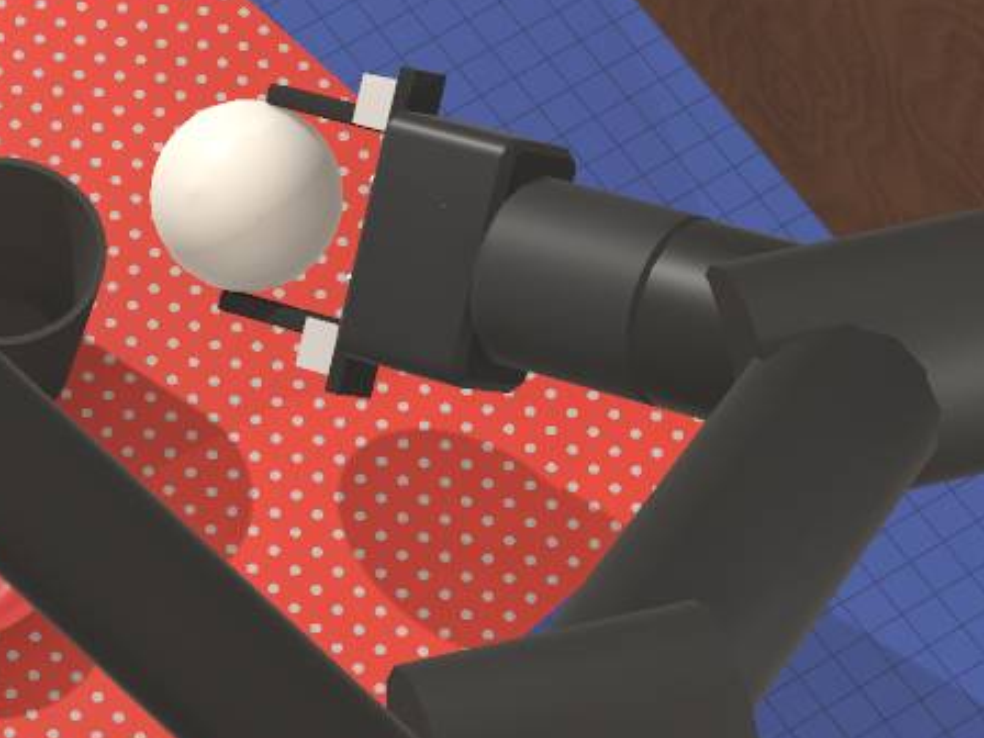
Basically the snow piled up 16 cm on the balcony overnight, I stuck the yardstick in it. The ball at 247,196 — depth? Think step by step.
True span ≈ 6.4 cm
Edge pixels: (152, 196), (341, 196)
Span in the image = 341 - 152 = 189 px
Focal length ≈ 5830 px
Depth = focal length × true span / span in the image = 5830 × 6.4 / 189 = 197.4 cm
